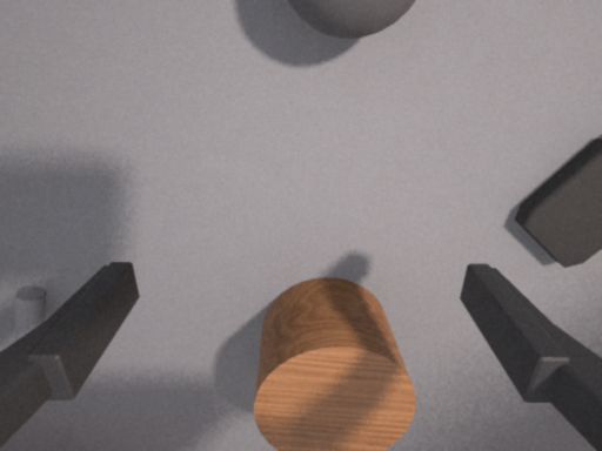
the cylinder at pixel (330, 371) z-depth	129 mm
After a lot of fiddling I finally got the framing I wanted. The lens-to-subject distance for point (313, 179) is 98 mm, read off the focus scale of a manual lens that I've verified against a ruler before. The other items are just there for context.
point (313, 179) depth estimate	98 mm
